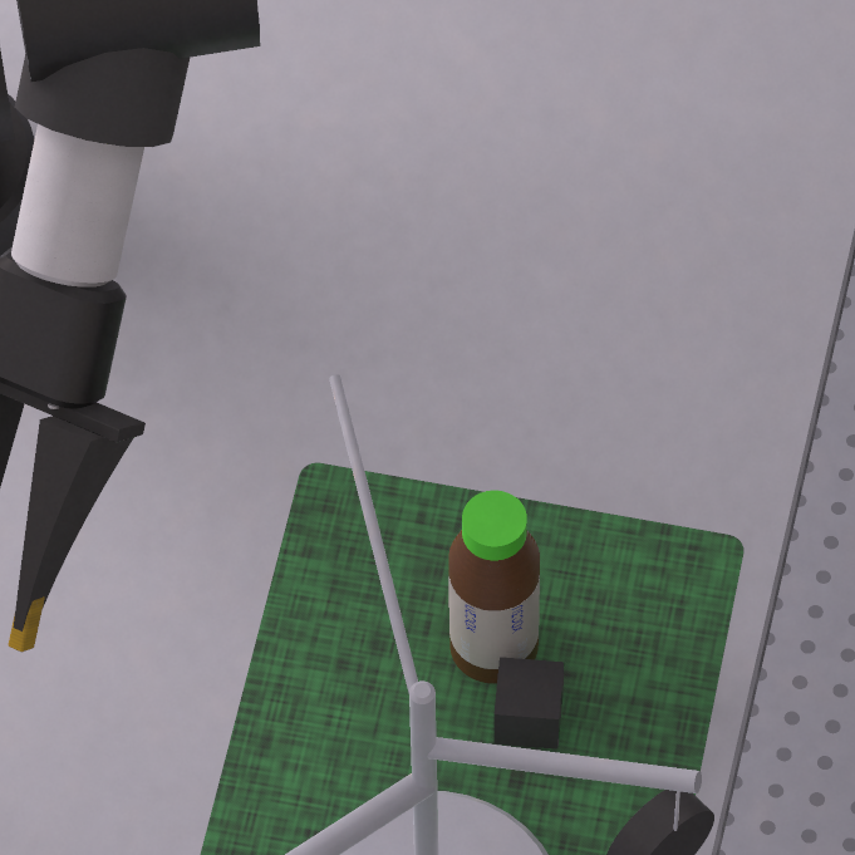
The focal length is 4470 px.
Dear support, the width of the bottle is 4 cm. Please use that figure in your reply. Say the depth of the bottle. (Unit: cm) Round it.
200
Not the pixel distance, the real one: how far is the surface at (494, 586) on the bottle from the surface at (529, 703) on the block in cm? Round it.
7
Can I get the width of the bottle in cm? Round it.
4
